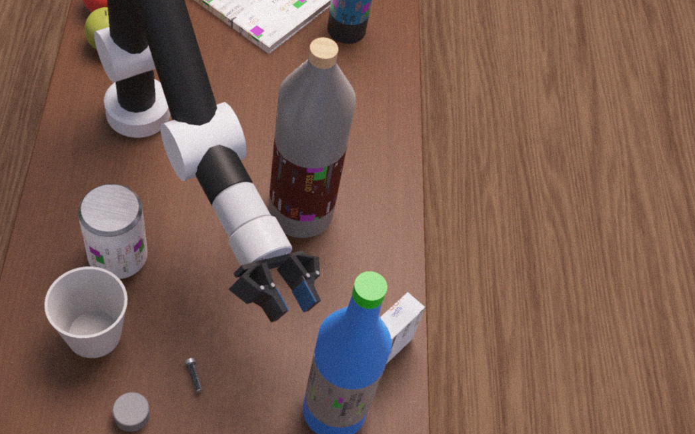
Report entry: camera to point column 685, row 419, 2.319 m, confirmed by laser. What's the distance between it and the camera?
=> 2.319 m.
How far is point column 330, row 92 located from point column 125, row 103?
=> 0.407 m.
